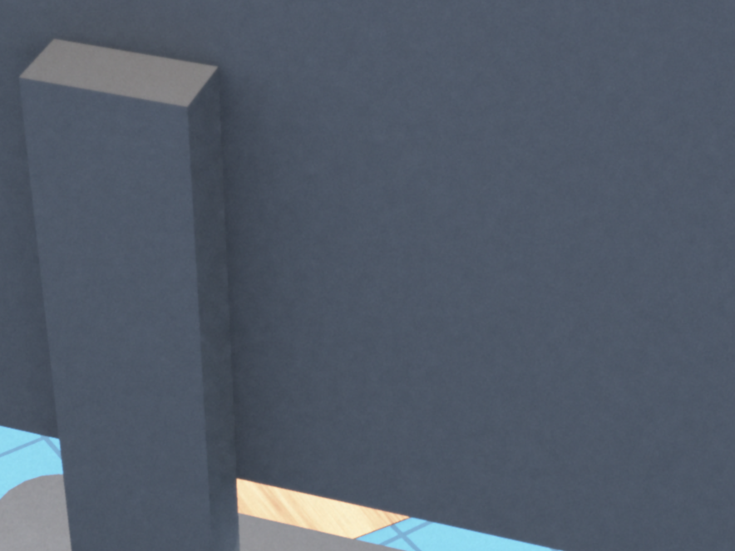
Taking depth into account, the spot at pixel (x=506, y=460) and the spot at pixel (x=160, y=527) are 0.126 meters apart.
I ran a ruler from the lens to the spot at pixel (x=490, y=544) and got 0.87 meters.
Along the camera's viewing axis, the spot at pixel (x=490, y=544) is 0.87 meters out.
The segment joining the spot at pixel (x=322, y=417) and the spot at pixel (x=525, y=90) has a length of 0.155 meters.
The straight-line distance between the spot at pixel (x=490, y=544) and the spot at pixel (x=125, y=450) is 0.219 meters.
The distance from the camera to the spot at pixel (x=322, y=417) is 0.706 meters.
